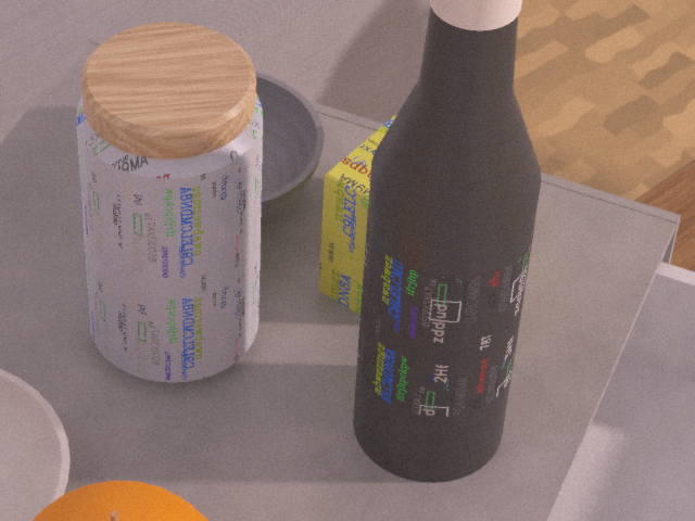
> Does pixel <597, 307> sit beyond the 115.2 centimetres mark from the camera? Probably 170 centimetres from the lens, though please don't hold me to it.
No
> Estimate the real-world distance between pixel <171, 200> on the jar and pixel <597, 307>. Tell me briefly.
Somewhere around 21.2 centimetres.
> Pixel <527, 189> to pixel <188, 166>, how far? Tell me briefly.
Roughly 12.5 centimetres in a straight line.
